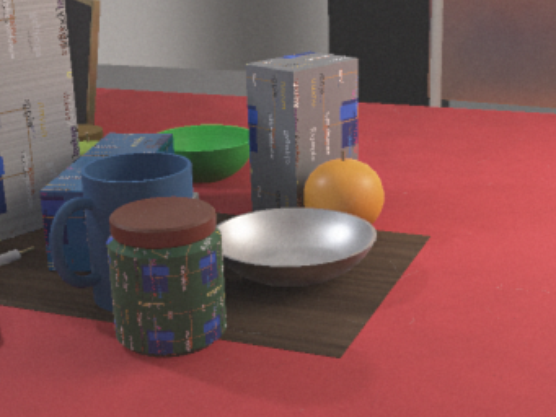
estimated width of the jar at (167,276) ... 0.079m
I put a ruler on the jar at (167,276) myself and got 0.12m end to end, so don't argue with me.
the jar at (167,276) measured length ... 0.12m
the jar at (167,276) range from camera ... 0.686m
